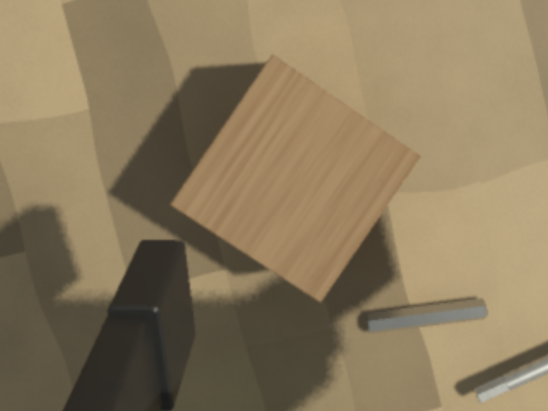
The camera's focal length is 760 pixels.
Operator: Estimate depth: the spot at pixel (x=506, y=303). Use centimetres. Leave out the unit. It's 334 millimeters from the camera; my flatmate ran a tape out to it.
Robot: 33.4
